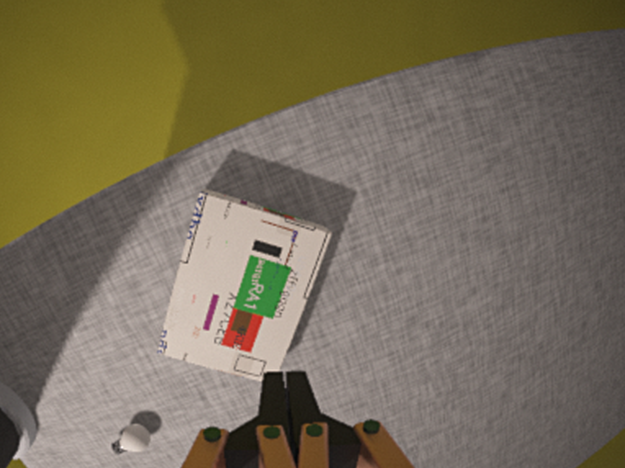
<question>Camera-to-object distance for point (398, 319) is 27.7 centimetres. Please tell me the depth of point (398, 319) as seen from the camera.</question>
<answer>27.7 centimetres.</answer>
